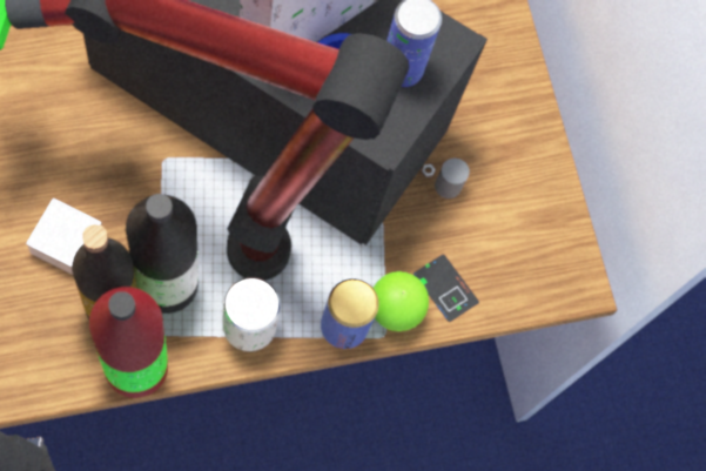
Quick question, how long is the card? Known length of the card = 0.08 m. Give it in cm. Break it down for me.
Actual span ≈ 8.0 cm (from the question)
There's nothing to calculate: the length is 8.0 cm.
